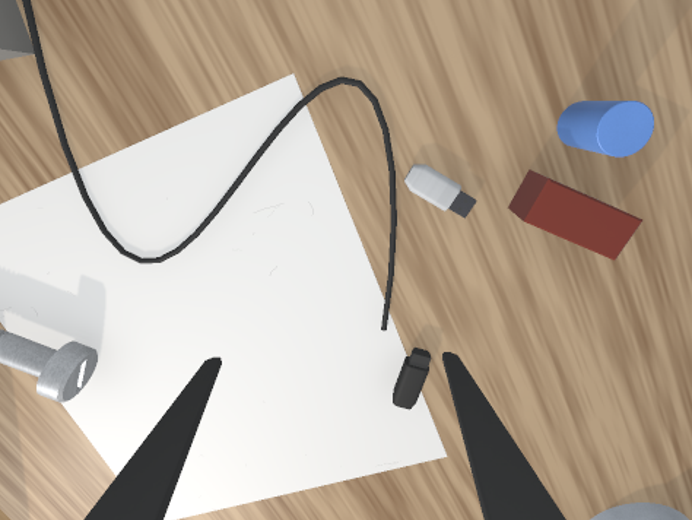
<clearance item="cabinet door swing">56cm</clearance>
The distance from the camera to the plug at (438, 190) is 23cm.
